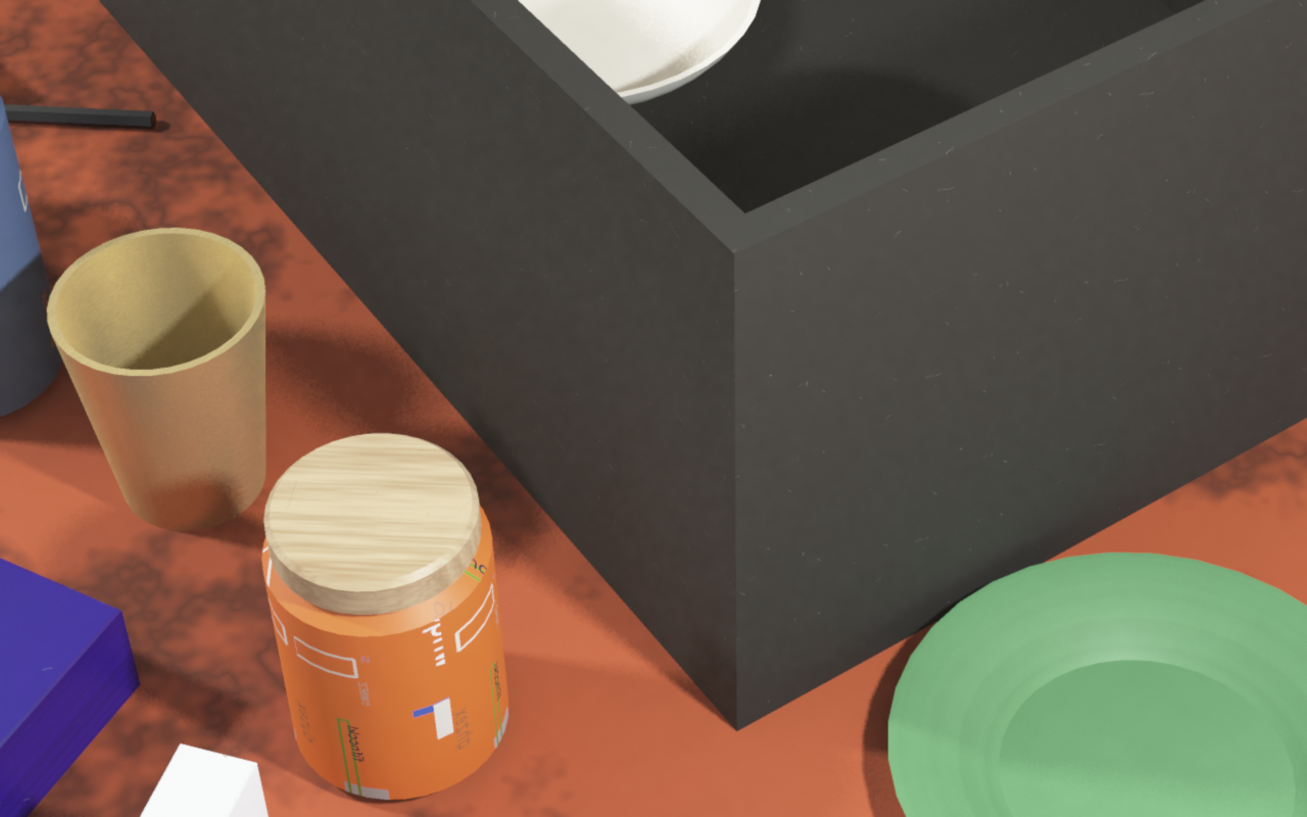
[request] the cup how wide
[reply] 6.8 cm
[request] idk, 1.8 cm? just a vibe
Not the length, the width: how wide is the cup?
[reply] 6.8 cm
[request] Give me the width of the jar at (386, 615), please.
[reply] 7.2 cm
